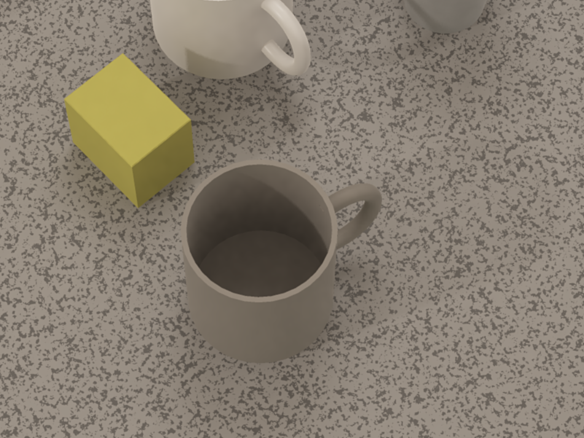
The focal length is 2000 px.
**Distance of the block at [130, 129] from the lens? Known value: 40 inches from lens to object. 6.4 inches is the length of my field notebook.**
40 inches.

